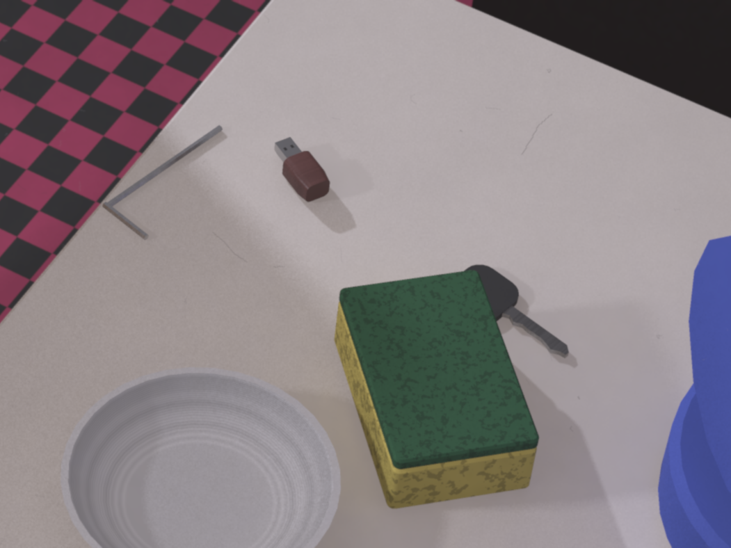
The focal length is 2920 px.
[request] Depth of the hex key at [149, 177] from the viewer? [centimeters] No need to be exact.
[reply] 129
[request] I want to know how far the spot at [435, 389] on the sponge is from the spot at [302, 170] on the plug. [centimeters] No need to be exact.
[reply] 15
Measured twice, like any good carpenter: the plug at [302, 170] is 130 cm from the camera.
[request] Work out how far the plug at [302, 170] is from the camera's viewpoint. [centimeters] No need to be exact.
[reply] 130
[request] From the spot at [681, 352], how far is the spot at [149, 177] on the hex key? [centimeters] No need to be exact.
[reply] 25
